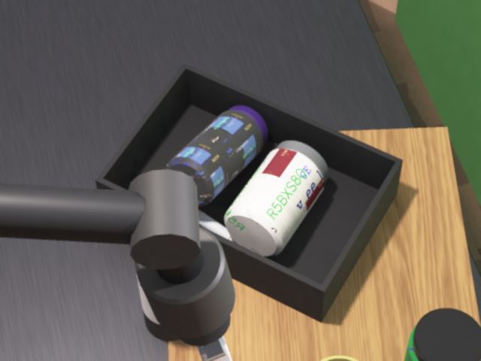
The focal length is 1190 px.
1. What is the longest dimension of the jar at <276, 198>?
0.5 feet
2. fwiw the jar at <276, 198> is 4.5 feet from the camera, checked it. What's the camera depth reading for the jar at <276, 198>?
4.5 feet
